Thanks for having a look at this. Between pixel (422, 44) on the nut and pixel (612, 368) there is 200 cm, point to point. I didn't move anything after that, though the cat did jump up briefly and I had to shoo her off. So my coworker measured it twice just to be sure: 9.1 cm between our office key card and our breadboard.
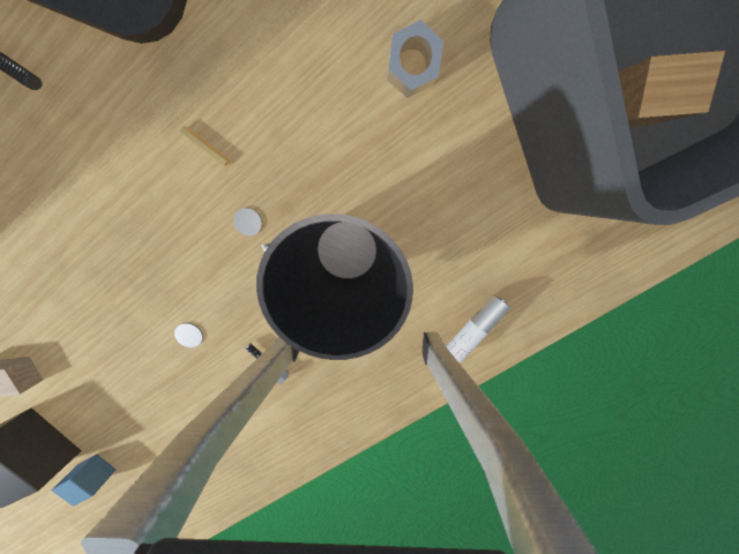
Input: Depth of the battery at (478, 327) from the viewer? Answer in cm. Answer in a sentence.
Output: That's 28.4 cm.
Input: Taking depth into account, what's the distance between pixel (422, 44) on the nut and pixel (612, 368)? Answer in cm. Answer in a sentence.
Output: It's 200 cm, as stated.
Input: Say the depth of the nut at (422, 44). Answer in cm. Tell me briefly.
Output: Depth: 21.4 cm.
